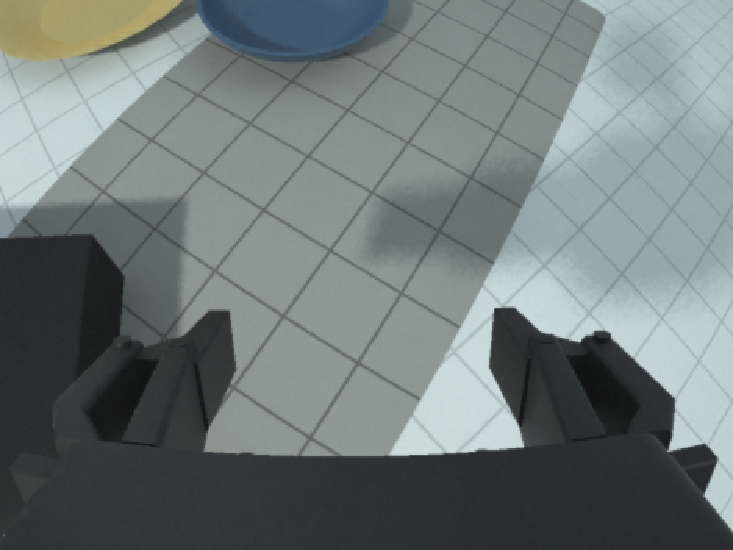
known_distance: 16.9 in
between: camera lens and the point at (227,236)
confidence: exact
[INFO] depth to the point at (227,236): 16.9 in.
